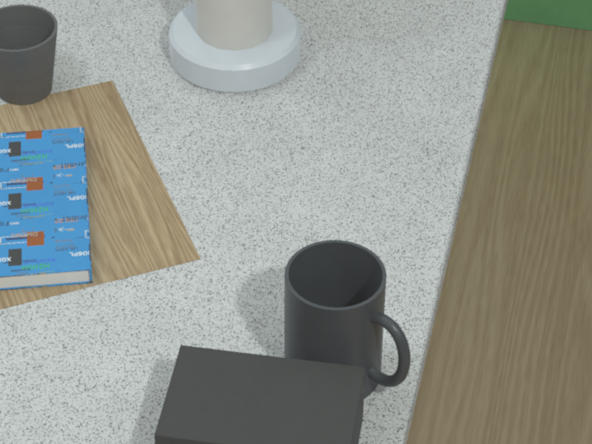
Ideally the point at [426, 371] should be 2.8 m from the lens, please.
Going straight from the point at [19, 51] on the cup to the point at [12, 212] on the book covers 0.18 m.
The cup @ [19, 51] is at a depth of 1.66 m.
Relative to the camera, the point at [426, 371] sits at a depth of 2.73 m.
